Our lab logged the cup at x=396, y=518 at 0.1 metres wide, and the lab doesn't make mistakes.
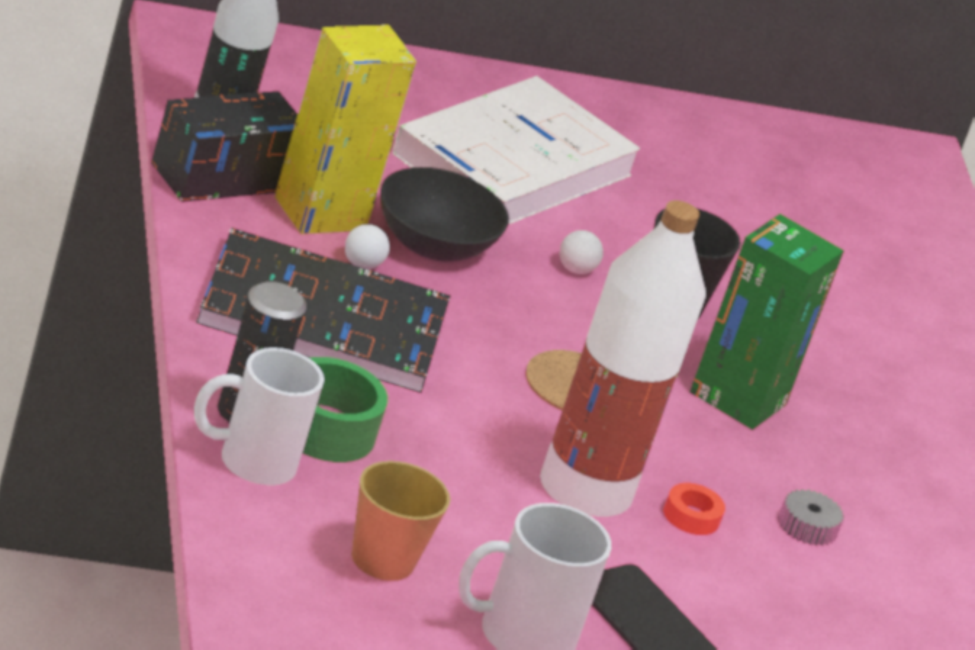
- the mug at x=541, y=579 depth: 5.12 metres
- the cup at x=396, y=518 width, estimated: 0.1 metres
